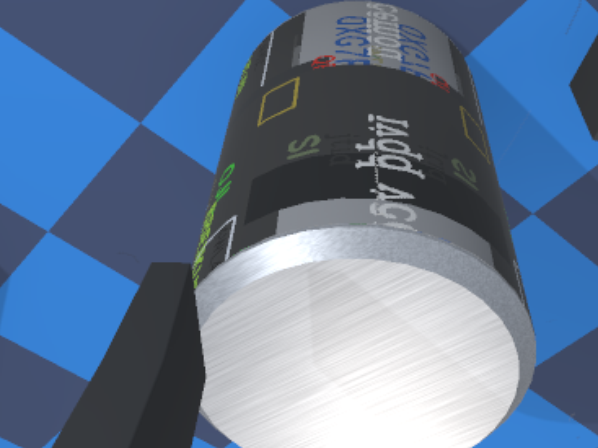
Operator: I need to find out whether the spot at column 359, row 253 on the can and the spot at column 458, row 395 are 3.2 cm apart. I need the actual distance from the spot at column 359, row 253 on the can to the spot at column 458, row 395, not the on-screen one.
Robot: ~4.2 cm
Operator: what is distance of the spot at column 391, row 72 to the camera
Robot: ~19 cm
